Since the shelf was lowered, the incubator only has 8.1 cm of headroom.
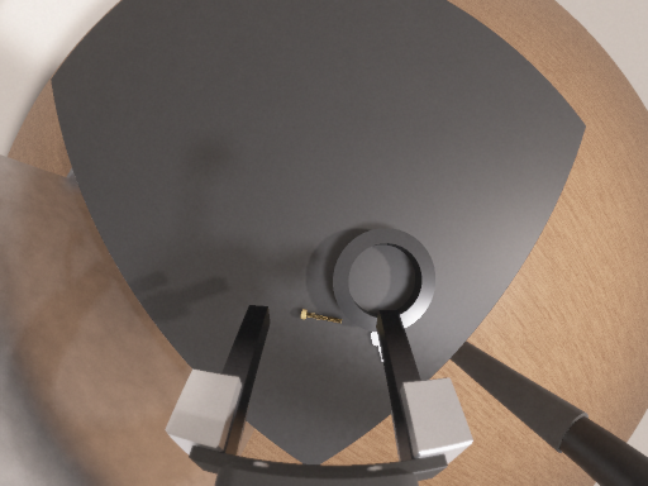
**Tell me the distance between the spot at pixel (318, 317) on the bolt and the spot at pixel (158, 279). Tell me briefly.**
Somewhere around 21.4 cm.

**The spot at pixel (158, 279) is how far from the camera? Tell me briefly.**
Approximately 28.8 cm.

